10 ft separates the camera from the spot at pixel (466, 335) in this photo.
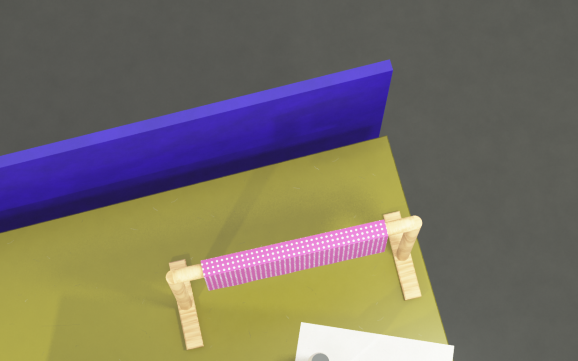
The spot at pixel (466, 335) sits 10 ft from the camera.
